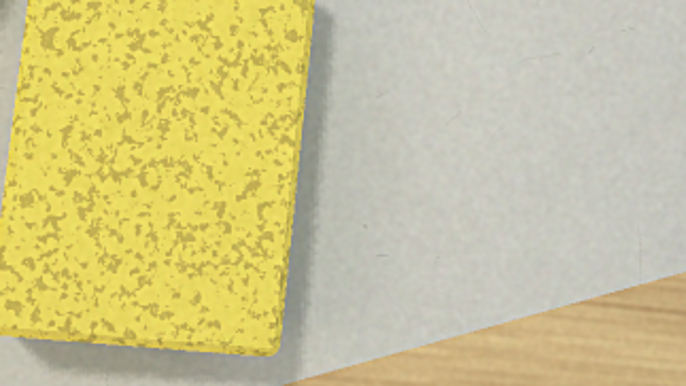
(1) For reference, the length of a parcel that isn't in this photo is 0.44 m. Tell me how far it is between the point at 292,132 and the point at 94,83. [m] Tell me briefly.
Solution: Measured in 3D, the distance from the point at 292,132 to the point at 94,83 is 0.044 m.
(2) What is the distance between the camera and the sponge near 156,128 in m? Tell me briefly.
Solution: Along the camera's viewing axis, the sponge near 156,128 is 0.219 m out.
